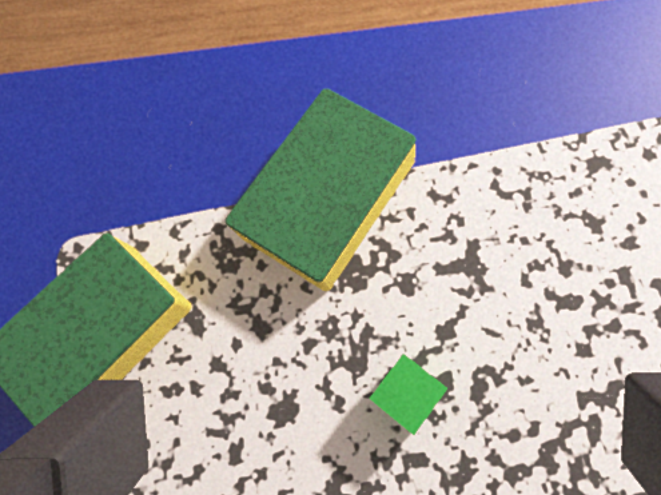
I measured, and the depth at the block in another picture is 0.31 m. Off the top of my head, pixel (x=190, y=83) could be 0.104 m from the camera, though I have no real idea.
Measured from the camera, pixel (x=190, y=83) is 0.396 m away.
